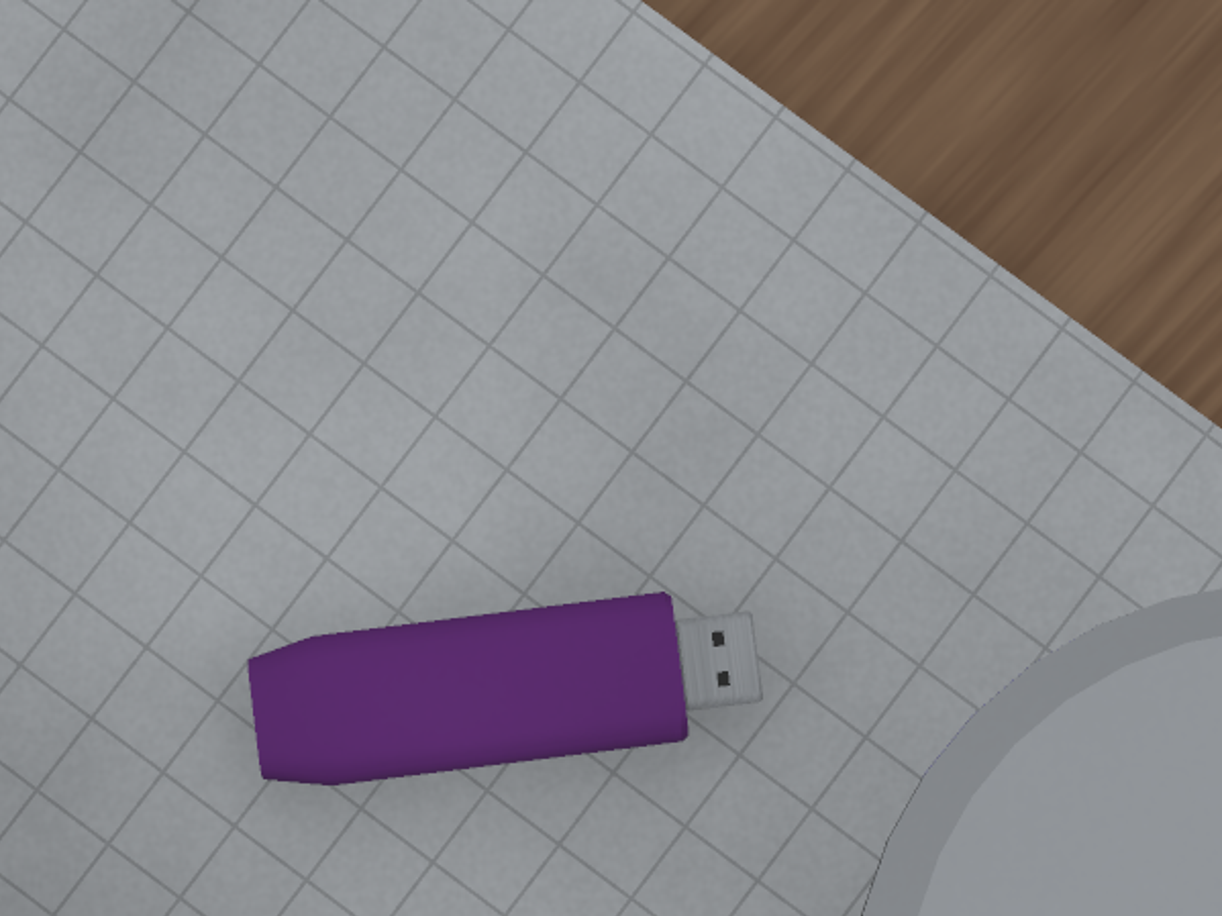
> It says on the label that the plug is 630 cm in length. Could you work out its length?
I think there's been a mix-up: it looks like 4.5 cm, not 630 cm.
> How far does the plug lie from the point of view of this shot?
71 cm
